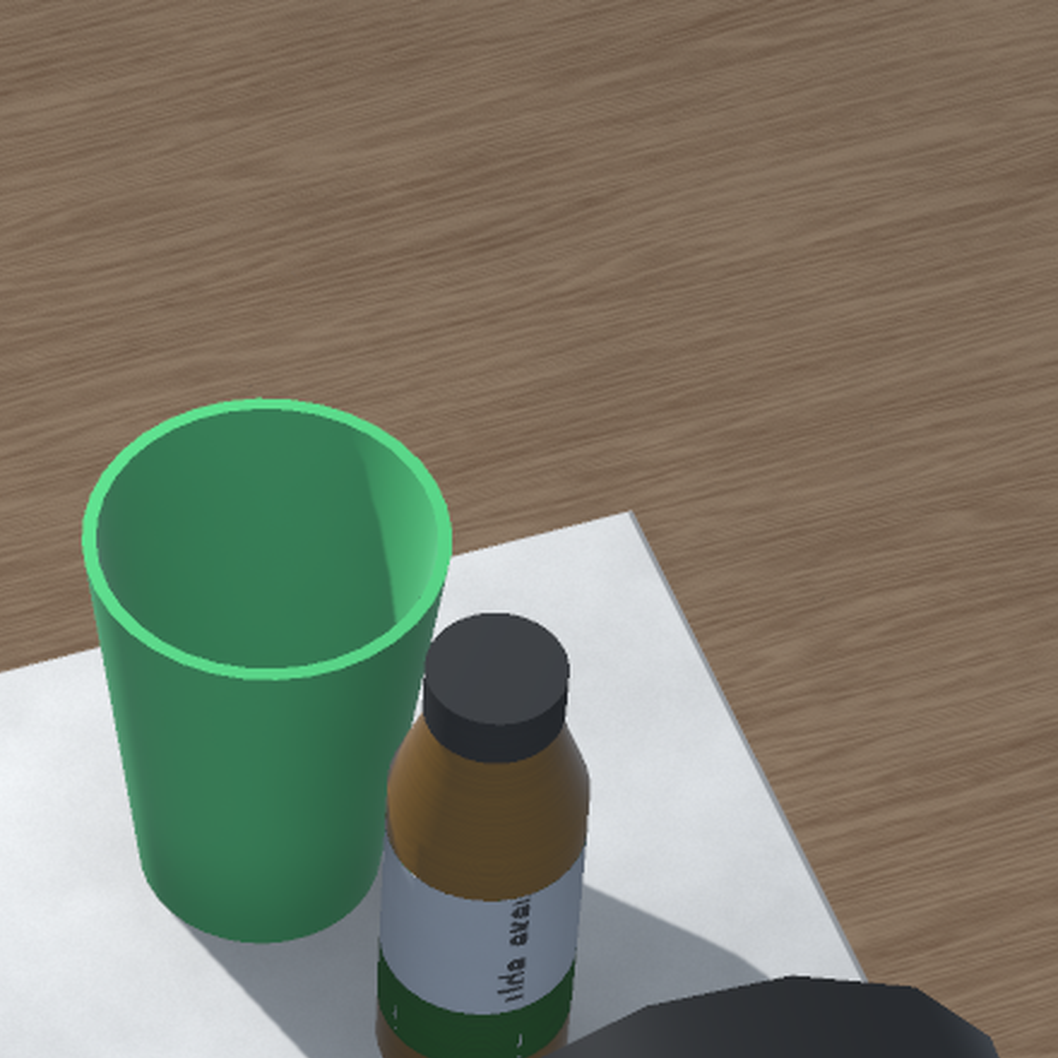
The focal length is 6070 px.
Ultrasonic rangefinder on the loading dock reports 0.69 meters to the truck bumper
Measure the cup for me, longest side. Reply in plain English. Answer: It measures roughly 0.12 meters.
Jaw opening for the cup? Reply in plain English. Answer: Just about 0.07 meters.
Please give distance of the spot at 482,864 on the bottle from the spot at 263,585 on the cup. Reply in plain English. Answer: My estimate is 0.12 meters.
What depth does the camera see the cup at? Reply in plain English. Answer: That's 1.36 meters.
